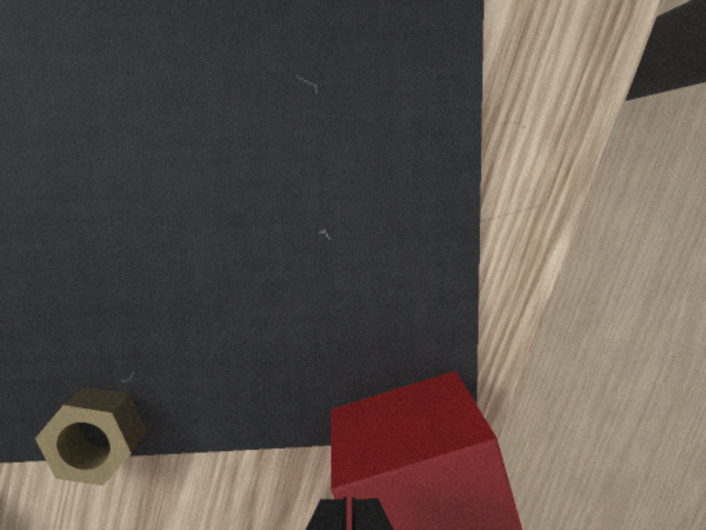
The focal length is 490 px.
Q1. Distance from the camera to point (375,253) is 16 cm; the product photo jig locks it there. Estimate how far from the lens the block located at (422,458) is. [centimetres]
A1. about 12.7 centimeters

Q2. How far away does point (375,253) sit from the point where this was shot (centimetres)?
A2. 16 centimeters

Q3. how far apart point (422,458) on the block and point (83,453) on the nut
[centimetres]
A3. about 11.4 centimeters

